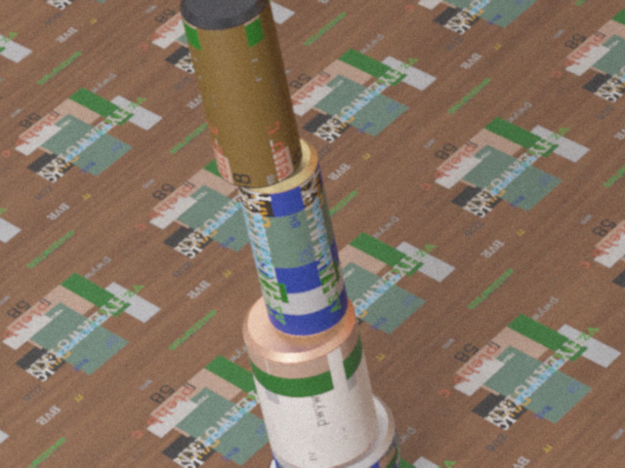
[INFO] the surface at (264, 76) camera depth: 176 centimeters
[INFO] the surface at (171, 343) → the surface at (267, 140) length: 43 centimeters
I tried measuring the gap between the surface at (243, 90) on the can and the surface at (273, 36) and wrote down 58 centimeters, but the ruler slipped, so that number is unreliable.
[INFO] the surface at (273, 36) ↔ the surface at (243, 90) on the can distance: 4 centimeters
